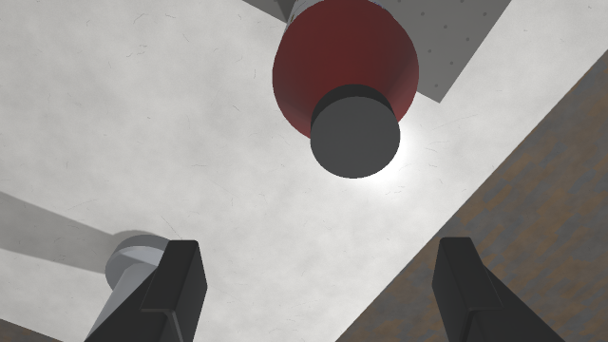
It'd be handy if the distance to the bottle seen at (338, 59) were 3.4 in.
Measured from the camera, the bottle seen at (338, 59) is 6.4 in away.
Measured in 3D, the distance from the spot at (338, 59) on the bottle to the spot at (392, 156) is 1.8 in.
